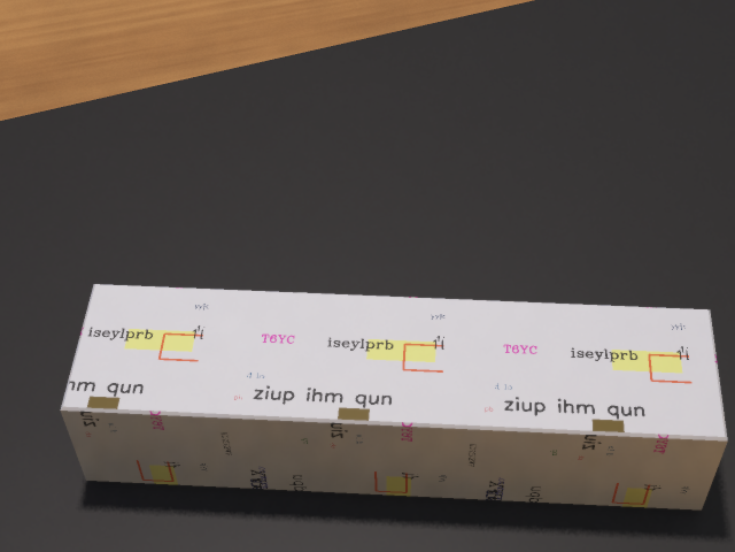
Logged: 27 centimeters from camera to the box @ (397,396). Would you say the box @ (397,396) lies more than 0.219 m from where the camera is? yes
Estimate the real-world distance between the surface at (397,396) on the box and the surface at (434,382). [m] about 0.009 m
